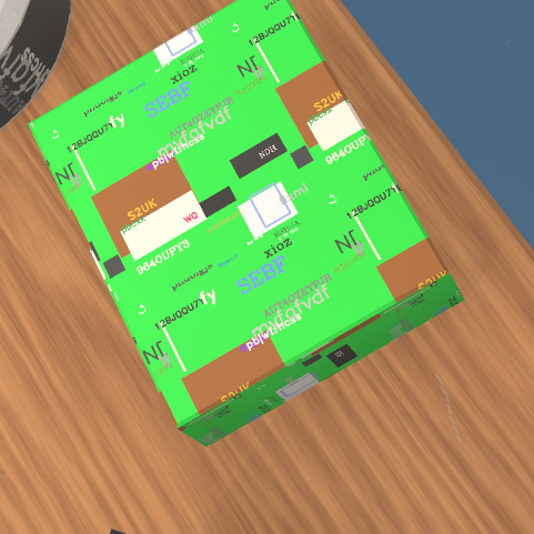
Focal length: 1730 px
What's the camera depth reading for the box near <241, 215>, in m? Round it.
I'd say 0.41 m.
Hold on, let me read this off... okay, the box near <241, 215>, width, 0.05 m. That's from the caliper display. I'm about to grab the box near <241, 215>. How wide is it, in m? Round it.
0.05 m, going by the figure you gave.
